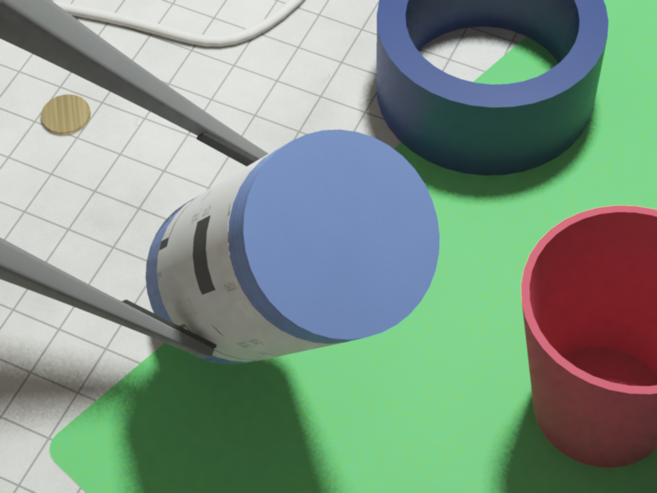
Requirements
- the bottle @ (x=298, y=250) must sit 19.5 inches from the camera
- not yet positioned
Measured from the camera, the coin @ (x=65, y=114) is 27.3 inches away.
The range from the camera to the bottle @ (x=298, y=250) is 18.1 inches.
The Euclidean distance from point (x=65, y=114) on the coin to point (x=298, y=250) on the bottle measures 10.5 inches.
